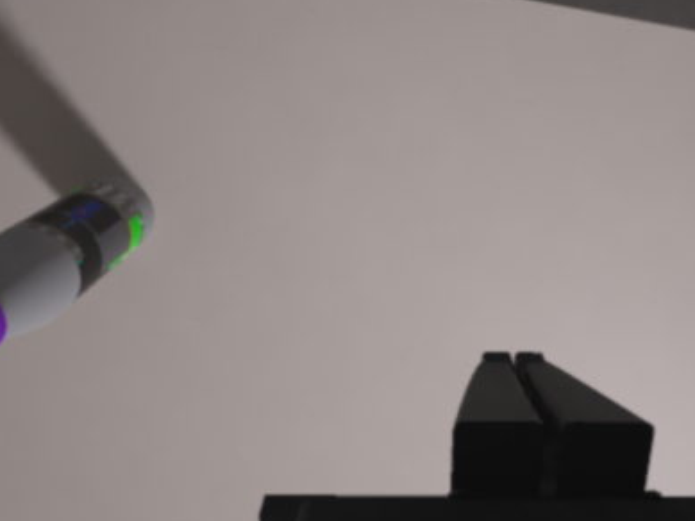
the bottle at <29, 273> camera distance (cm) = 27.8
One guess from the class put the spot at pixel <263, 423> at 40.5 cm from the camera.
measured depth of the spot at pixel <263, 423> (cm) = 42.6
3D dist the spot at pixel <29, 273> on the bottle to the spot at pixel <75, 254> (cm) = 2.6
